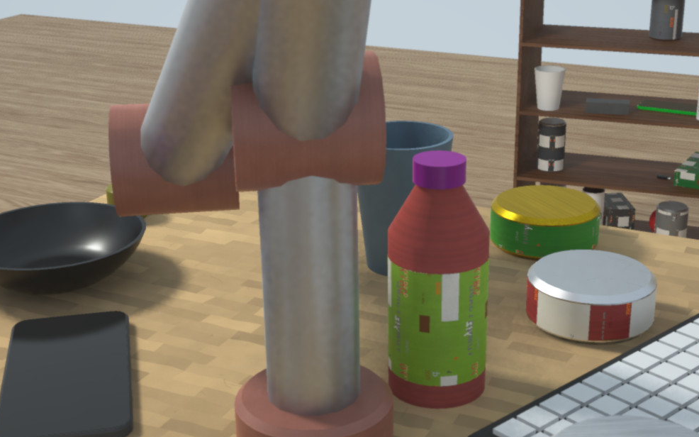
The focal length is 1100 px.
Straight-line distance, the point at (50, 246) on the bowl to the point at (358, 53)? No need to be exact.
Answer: 18 inches
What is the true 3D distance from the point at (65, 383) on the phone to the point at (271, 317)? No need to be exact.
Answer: 7 inches
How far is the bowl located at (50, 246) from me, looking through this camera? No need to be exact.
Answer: 34 inches
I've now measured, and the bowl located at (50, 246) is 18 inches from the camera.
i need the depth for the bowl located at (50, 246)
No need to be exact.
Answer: 18 inches
